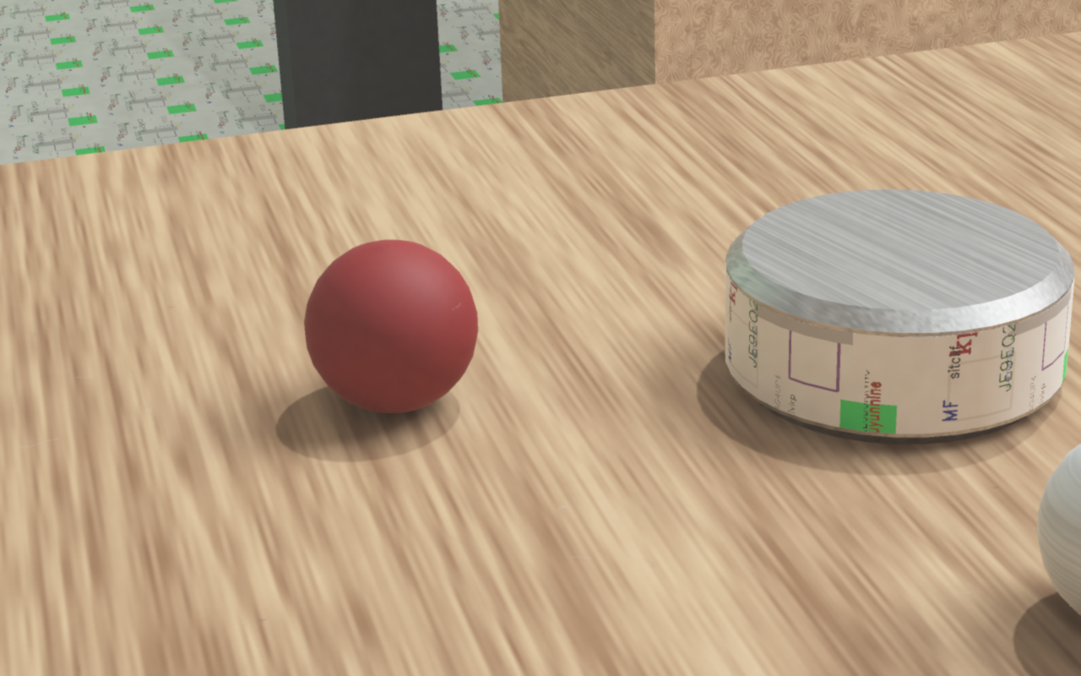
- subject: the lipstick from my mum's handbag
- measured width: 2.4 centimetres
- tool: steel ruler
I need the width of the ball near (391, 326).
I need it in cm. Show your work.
Depth ~ 48.6 cm
Opposite edges: (327, 267), (454, 384)
Apparent span = sqrt((454 - 327)**2 + (384 - 267)**2) = 173 px
Focal length ~ 2010 px
Physical span = depth * apparent span / focal length = 48.6 * 173 / 2010 = 4.2 cm
